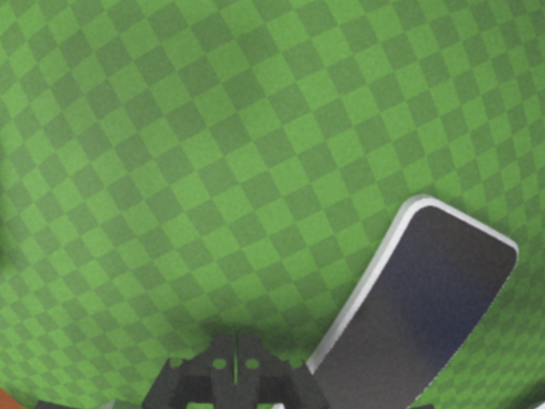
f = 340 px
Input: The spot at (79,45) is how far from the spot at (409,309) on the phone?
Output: 0.156 meters
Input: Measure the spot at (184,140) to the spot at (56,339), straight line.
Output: 0.116 meters
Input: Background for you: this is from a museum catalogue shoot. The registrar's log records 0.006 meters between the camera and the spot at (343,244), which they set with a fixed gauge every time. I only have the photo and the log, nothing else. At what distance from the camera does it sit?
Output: 0.006 meters can't be right. It looks like about 0.122 meters.
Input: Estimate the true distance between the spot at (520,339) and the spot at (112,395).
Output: 0.228 meters
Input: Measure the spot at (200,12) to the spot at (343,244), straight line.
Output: 0.093 meters
